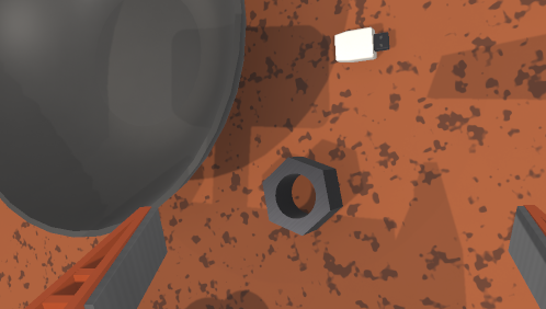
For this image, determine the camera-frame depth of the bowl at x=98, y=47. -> 281 mm
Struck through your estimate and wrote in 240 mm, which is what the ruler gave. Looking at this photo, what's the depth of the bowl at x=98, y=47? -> 240 mm
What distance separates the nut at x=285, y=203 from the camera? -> 181 mm
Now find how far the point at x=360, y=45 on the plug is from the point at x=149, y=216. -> 106 mm
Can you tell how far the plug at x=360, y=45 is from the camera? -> 166 mm
